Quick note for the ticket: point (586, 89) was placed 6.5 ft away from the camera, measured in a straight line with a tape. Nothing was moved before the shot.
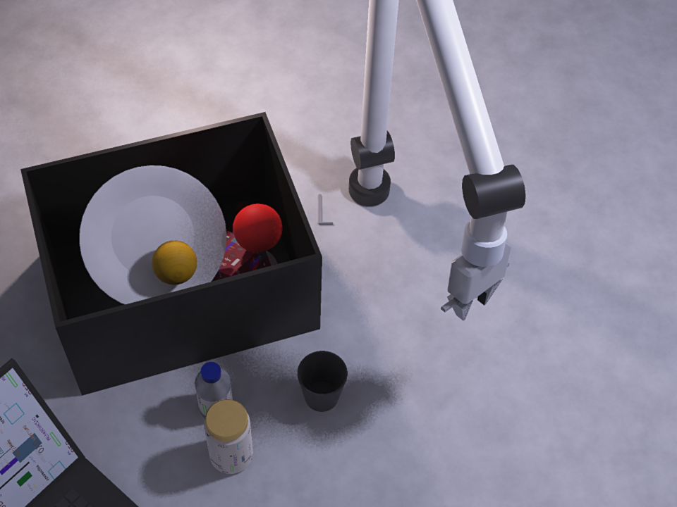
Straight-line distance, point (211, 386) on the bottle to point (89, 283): 1.1 ft.
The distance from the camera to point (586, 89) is 6.5 ft.
